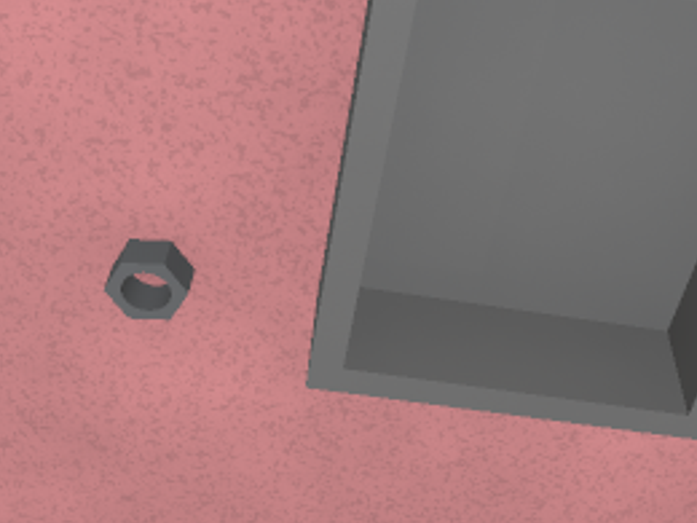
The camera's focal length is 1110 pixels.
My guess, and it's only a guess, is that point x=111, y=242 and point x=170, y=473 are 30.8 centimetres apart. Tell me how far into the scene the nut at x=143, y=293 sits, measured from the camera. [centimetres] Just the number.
25.5
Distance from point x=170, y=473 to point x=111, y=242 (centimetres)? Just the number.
7.7
